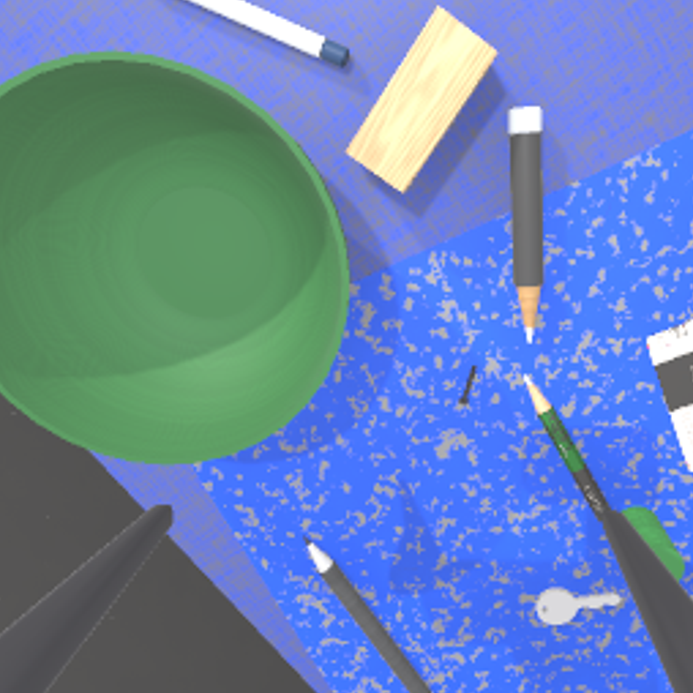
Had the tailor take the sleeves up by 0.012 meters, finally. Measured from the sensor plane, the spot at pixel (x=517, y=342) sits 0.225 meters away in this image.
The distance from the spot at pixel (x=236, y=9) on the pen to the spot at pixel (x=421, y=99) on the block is 0.074 meters.
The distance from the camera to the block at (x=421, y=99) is 0.183 meters.
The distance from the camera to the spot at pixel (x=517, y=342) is 0.225 meters.
